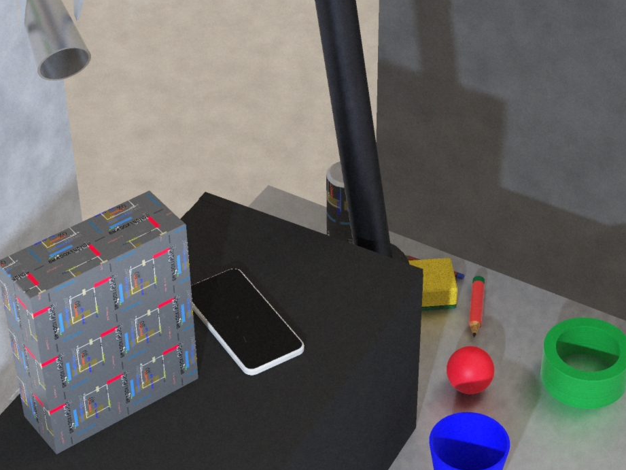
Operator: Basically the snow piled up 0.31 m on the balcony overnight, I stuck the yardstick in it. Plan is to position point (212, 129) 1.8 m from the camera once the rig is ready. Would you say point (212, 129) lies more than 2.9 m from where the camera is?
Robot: Yes.
